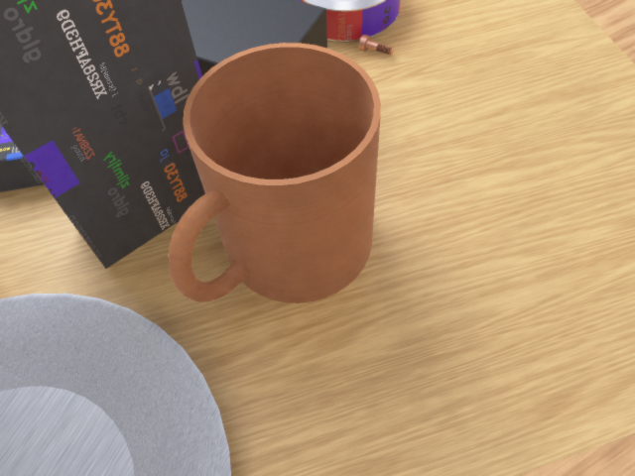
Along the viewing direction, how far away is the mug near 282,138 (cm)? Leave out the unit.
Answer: 32.4
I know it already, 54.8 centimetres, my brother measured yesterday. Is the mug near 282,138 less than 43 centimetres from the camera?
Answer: no
